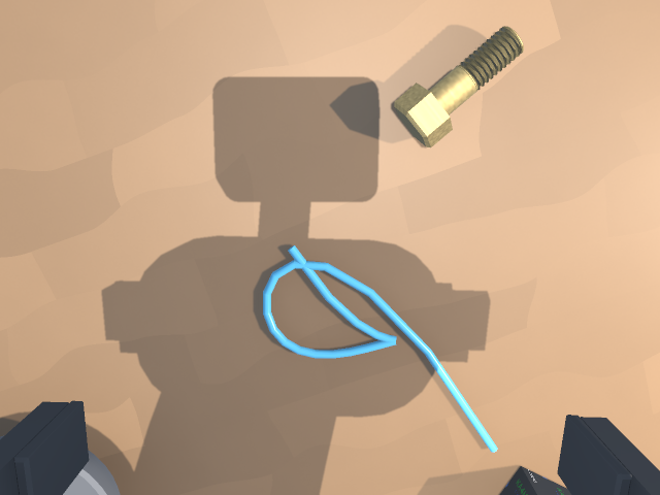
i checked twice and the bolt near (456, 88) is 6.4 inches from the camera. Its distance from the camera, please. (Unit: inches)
6.4 inches
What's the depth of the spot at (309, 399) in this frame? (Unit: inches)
8.2 inches
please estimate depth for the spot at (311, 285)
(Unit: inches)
7.7 inches
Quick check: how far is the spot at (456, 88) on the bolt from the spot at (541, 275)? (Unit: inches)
3.4 inches
